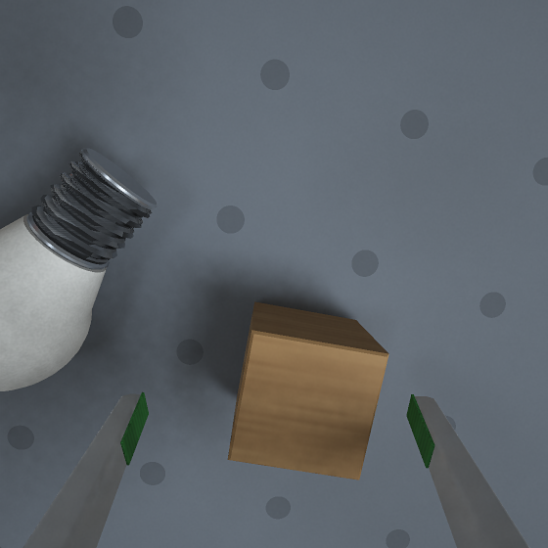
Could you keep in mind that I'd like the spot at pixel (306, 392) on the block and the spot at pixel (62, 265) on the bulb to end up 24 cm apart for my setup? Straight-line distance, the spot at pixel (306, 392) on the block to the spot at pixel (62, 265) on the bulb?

7.5 cm

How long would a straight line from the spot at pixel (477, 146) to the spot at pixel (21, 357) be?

15.9 cm

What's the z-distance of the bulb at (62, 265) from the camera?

10.2 cm

